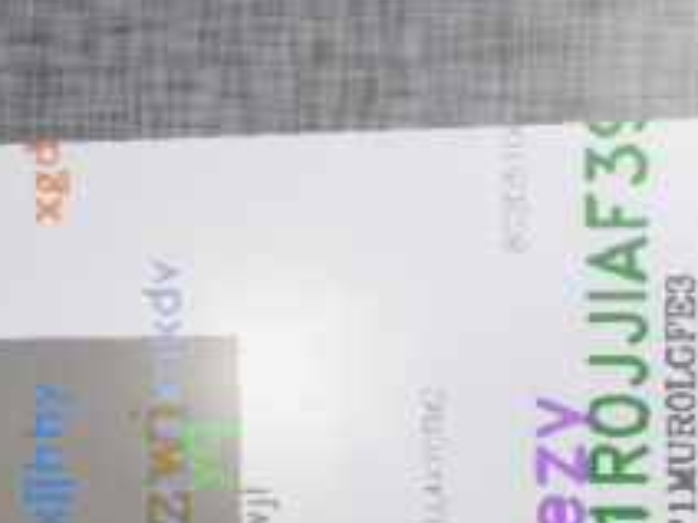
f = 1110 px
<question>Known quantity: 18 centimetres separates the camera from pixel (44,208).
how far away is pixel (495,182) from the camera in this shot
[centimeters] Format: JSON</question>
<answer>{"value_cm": 19}</answer>
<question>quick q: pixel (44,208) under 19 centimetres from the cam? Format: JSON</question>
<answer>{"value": true}</answer>
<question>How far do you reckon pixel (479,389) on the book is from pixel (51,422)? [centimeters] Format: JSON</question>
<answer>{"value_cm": 7}</answer>
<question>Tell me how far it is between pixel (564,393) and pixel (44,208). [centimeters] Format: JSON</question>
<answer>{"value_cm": 9}</answer>
